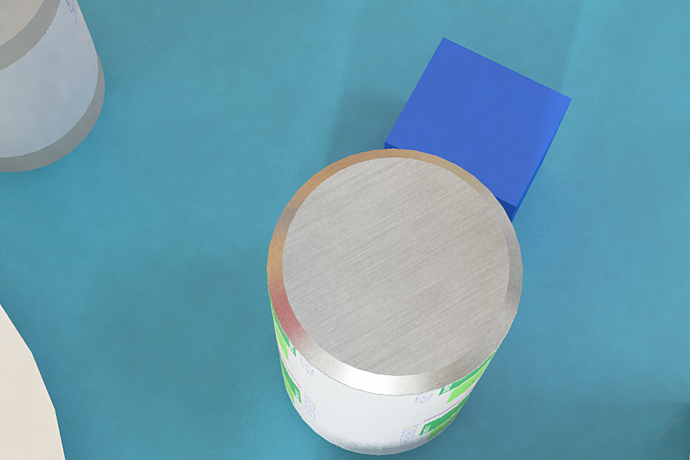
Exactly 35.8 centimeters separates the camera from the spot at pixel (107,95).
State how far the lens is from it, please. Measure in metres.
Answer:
0.358 m
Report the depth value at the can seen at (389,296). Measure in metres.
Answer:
approx. 0.244 m
